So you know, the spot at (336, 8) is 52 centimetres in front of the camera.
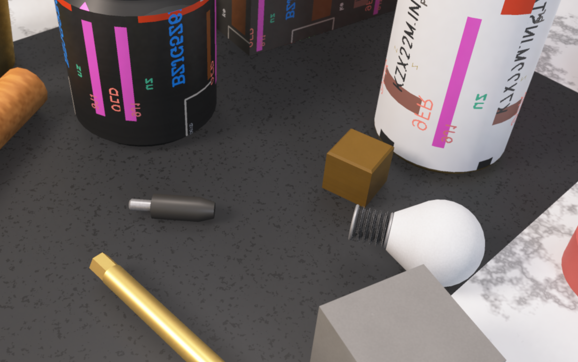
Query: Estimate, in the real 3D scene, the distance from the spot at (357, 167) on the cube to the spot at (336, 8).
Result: Around 20.2 centimetres
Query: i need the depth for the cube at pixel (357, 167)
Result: Around 36.5 centimetres
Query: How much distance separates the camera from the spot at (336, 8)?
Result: 52 centimetres
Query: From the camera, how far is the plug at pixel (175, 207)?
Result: Around 35.4 centimetres
